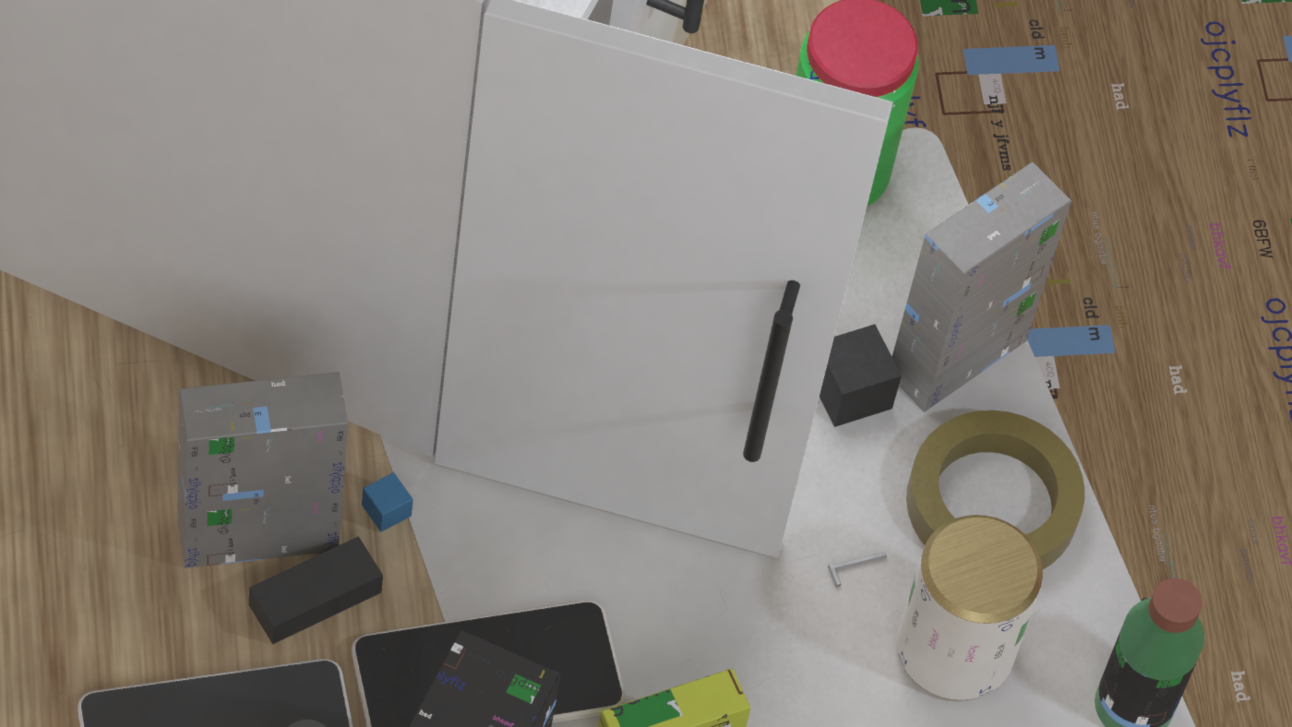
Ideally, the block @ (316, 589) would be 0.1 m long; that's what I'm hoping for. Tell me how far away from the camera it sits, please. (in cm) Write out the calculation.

Real span ≈ 8.0 cm
Edge pixels: (256, 617), (374, 562)
Span in pixels = √((374 - 256)² + (617 - 562)²) = 130 px
Focal length ≈ 4460 px
Depth = focal length × real span / span in pixels = 4460 × 8.0 / 130 = 274.5 cm
